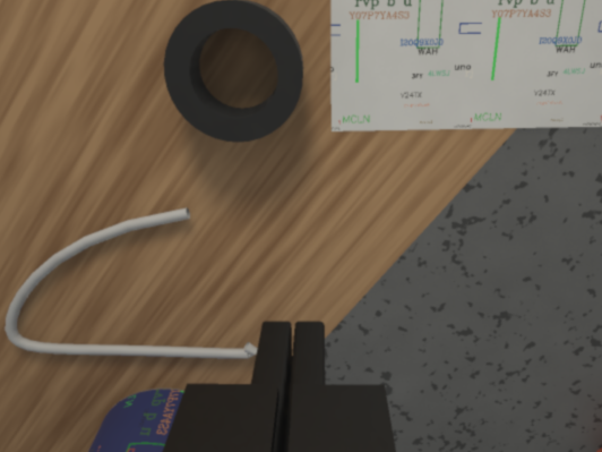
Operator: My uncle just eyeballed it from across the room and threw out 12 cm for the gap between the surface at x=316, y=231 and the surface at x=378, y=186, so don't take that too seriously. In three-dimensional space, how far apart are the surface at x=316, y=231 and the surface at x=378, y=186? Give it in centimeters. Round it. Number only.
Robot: 3
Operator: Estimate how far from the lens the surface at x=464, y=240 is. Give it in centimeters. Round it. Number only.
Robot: 24
